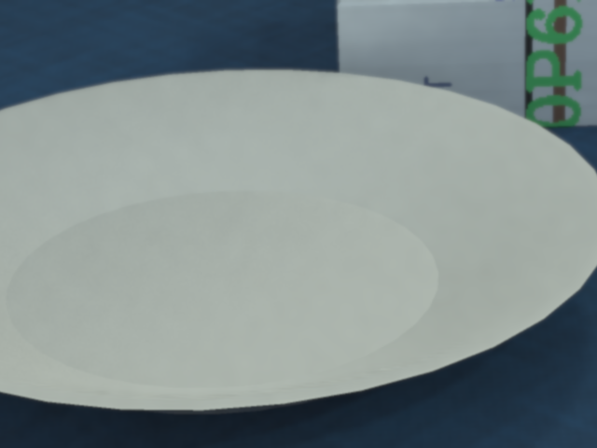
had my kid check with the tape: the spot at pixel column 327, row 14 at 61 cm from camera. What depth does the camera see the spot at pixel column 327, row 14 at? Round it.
61 cm

